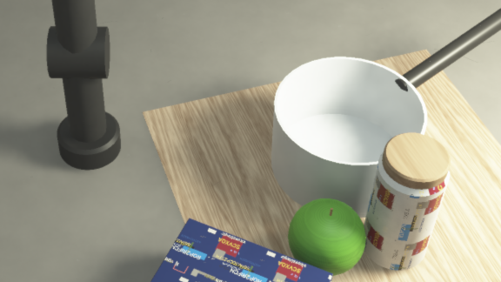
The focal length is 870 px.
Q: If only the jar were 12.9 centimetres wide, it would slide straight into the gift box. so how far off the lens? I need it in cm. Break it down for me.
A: Real span: about 6.8 cm
Opposite edges: (371, 191), (439, 211)
Span in pixels = sqrt((439 - 371)^2 + (211 - 191)^2) = 71 px
Distance from the camera = focal length * real span / span in pixels = 870 * 6.8 / 71 = 83.3 cm
